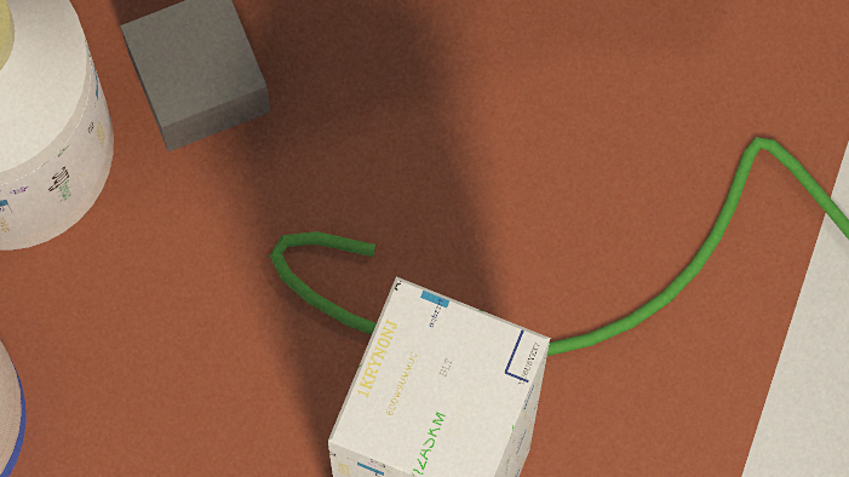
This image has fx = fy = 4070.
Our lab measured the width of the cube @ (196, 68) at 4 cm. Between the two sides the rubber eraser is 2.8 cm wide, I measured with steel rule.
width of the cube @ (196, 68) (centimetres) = 4
